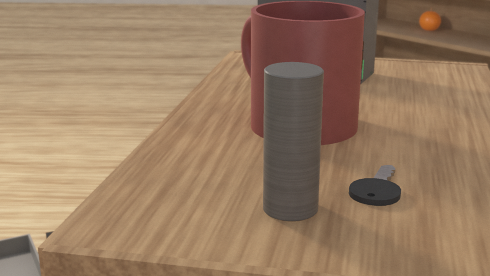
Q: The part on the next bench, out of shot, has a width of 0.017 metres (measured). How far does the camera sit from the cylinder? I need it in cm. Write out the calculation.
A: Actual span ~ 2.7 cm
Endpoints: (263, 141), (320, 142)
Span in the image = sqrt((320 - 263)**2 + (142 - 141)**2) = 57 px
Focal length ~ 680 px
Depth = focal length * actual span / span in the image = 680 * 2.7 / 57 = 32.2 cm
